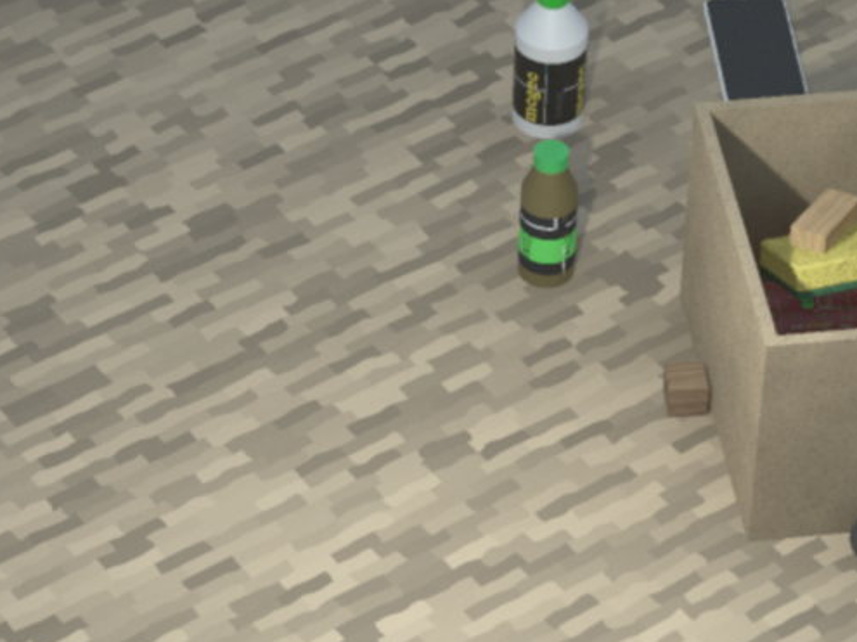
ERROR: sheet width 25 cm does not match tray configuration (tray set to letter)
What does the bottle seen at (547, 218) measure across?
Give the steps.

Depth ≈ 353.5 cm
Endpoints: (519, 213), (575, 215)
Apparent size = √((575 − 519)² + (215 − 213)²) = 56 px
Focal length ≈ 4090 px
Physical size = depth × apparent size / focal length = 353.5 × 56 / 4090 = 4.8 cm
